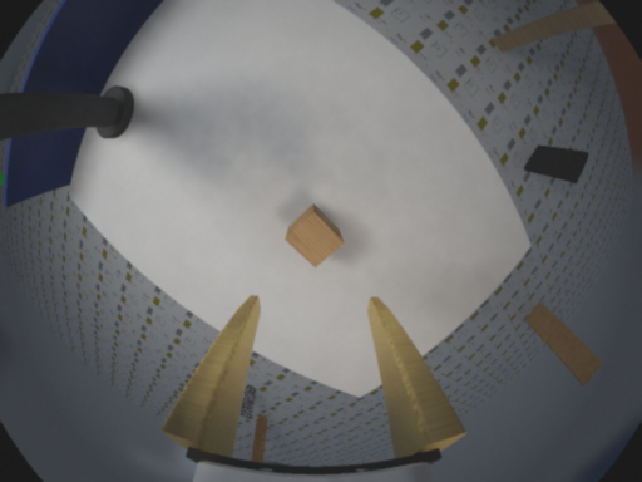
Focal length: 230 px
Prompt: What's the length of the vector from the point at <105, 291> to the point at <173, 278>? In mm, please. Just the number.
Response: 2048

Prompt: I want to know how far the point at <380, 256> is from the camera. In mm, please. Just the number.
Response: 339

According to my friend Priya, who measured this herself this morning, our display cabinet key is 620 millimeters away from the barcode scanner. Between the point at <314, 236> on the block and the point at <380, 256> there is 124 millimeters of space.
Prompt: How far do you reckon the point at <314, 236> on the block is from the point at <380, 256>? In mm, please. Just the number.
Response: 124

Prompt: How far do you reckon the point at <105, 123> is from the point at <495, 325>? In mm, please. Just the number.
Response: 2774

